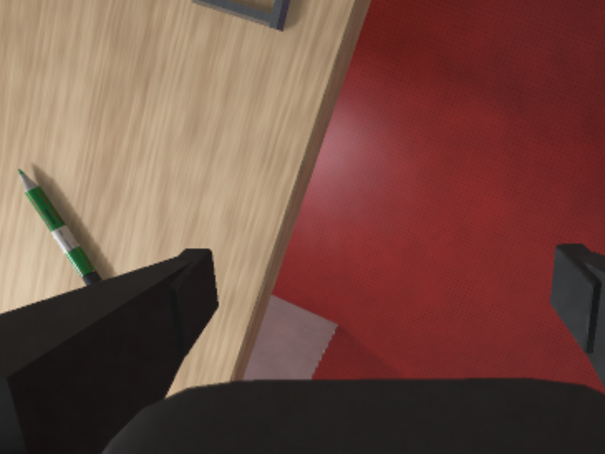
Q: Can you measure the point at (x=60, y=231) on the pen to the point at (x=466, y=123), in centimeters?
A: 85.8
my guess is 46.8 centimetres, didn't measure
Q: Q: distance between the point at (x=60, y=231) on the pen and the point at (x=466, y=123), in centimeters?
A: 85.8
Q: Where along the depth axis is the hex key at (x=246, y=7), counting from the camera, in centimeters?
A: 25.7
